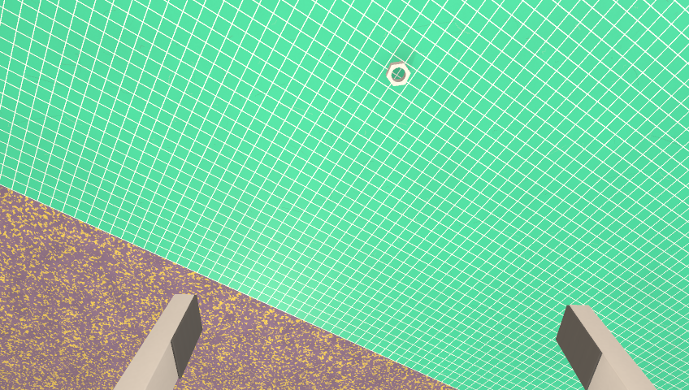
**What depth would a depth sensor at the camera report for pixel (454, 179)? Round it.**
0.29 meters

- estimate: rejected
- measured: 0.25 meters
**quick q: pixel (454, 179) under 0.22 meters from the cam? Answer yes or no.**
no

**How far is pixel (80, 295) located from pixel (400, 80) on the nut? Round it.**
1.11 meters

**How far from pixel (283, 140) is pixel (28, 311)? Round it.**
1.18 meters

